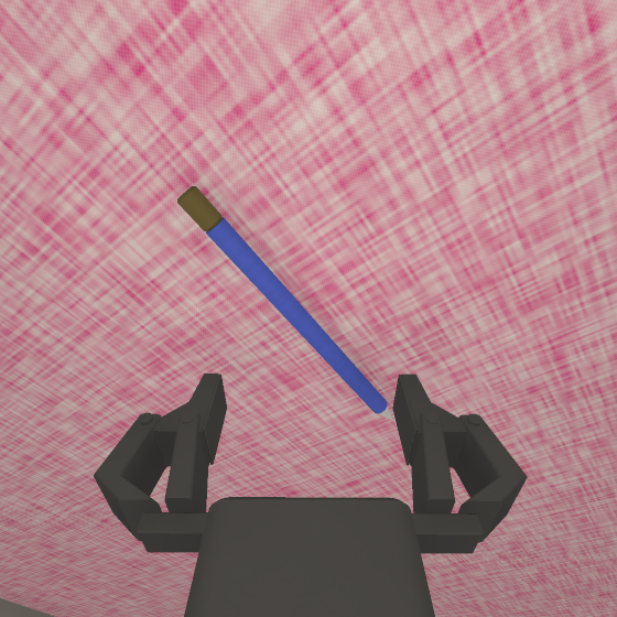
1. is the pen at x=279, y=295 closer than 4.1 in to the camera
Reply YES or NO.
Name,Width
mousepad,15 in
NO
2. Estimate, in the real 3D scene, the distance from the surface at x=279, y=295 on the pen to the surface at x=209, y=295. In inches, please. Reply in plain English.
1.3 in or so.
